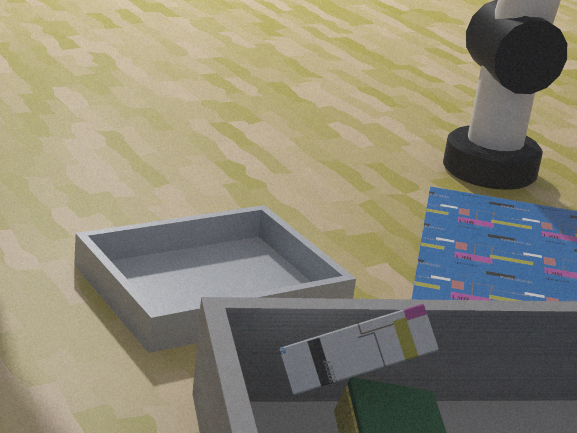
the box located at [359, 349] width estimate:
28 millimetres
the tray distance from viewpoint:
930 millimetres
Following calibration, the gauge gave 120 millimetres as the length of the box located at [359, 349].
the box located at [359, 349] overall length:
120 millimetres
